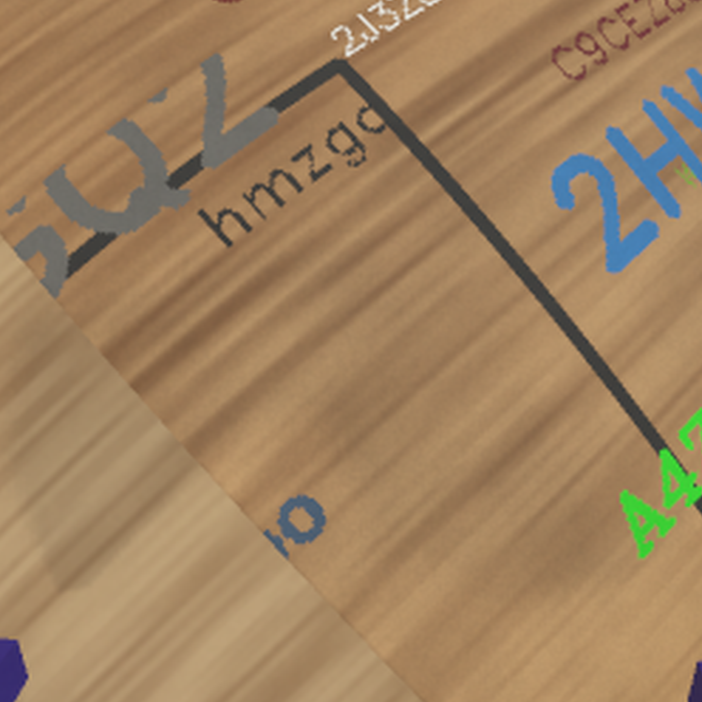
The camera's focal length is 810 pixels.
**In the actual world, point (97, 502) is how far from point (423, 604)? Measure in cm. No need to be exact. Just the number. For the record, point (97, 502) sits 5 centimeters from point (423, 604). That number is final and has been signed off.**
5

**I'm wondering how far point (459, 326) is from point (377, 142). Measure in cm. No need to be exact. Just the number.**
3

